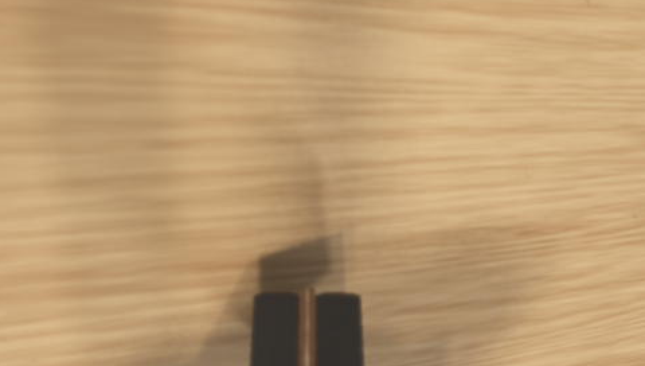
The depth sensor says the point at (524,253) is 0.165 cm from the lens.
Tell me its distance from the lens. That 0.165 cm doesn't fit this picture. I'd estimate 0.165 metres.
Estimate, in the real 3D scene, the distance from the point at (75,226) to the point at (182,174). Roughly 0.018 metres
